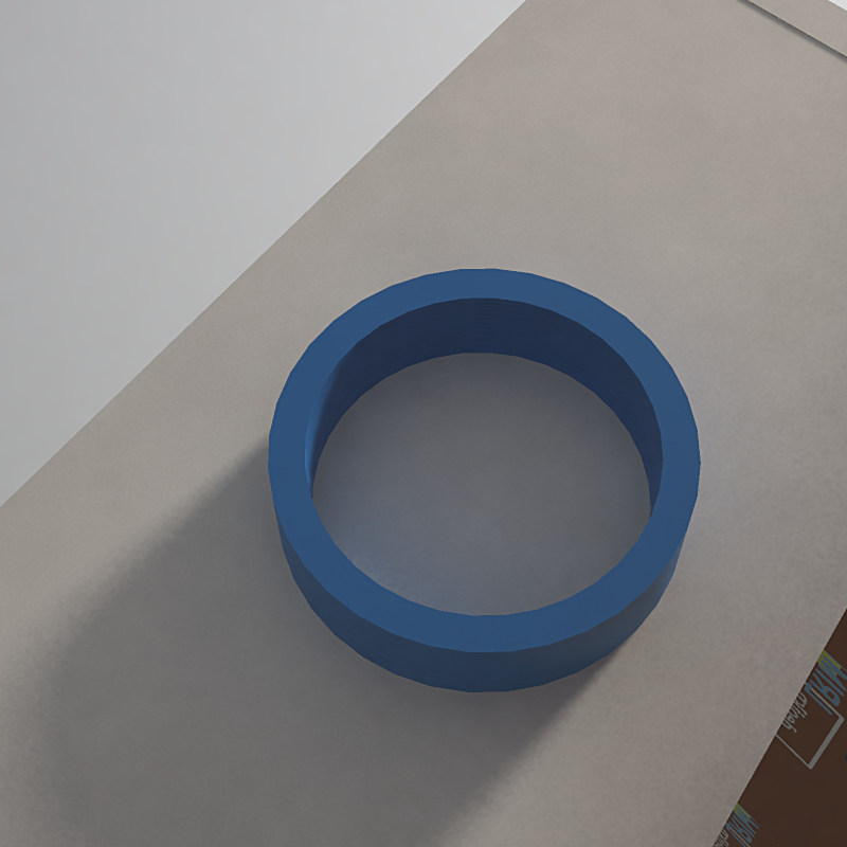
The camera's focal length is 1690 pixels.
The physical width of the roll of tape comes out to 9 cm.
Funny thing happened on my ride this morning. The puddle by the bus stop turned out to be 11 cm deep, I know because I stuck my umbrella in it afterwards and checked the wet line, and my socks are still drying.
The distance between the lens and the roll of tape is 38.7 cm.
